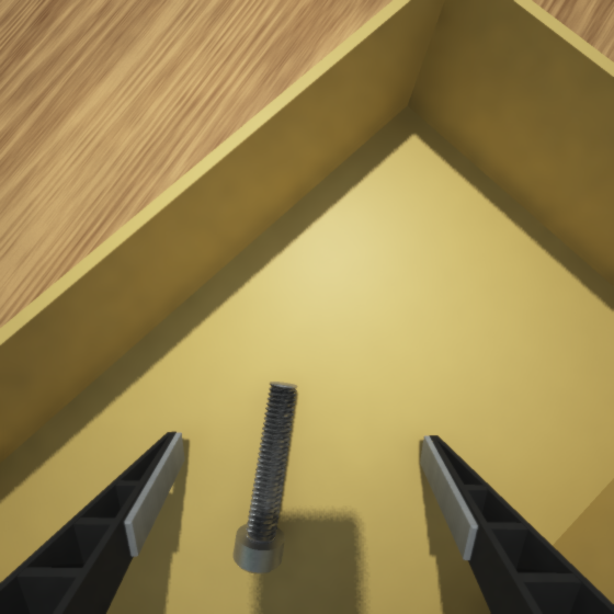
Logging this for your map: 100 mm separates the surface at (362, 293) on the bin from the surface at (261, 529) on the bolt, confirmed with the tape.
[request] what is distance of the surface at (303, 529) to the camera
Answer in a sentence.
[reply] Measured from the camera, the surface at (303, 529) is 128 mm away.
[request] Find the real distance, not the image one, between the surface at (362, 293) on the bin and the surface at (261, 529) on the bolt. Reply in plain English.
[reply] Straight-line distance, the surface at (362, 293) on the bin to the surface at (261, 529) on the bolt: 100 mm.
